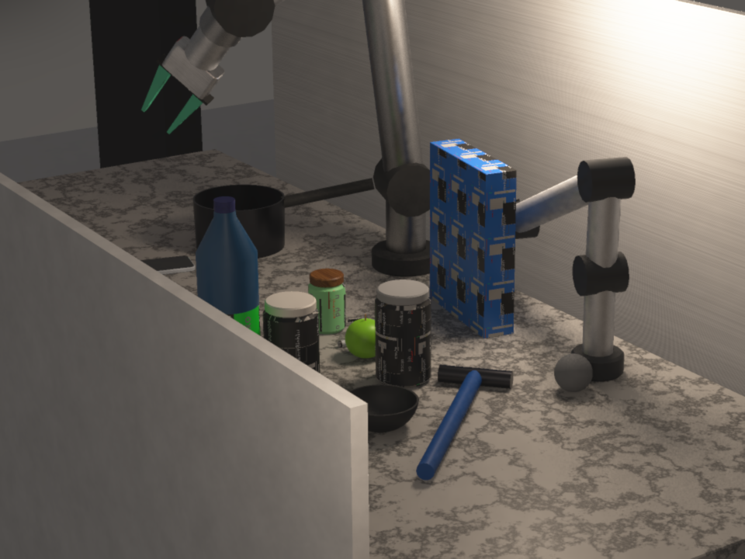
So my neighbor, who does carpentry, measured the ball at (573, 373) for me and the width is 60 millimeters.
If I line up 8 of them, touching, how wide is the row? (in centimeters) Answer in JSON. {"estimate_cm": 48}
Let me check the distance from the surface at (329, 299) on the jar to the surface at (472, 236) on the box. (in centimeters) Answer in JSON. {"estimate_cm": 27}
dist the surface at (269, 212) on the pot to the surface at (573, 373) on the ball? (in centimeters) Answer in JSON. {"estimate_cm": 88}
